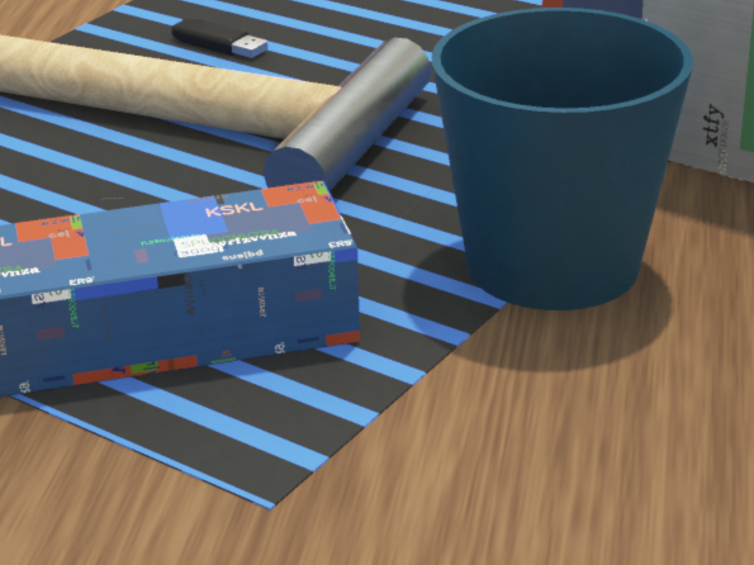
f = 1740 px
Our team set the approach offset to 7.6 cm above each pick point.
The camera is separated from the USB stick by 79.9 cm.
